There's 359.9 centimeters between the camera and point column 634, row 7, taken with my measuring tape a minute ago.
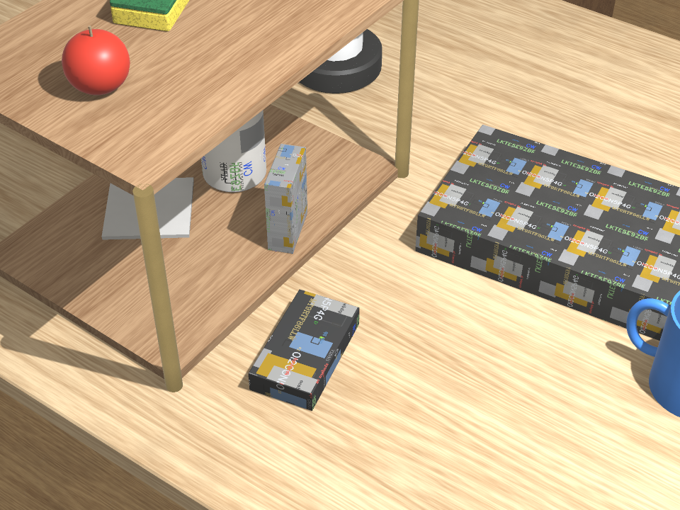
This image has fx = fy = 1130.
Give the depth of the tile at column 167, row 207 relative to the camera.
~153.1 centimeters
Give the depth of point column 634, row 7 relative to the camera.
359.9 centimeters
